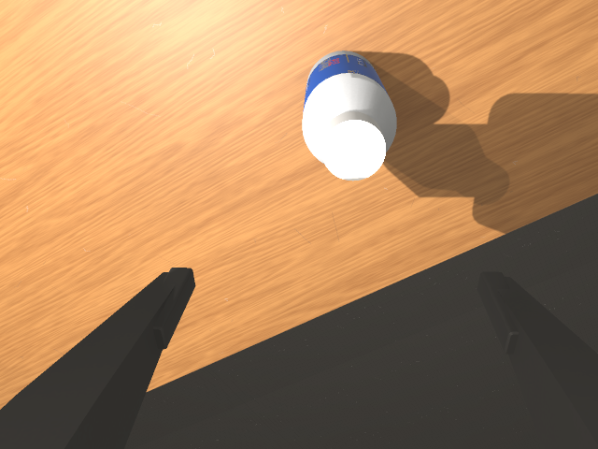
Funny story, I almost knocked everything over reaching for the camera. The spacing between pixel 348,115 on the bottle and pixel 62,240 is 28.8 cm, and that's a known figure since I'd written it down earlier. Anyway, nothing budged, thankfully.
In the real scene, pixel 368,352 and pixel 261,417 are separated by 50 cm, point to point.
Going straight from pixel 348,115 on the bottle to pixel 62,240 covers 28.8 cm.
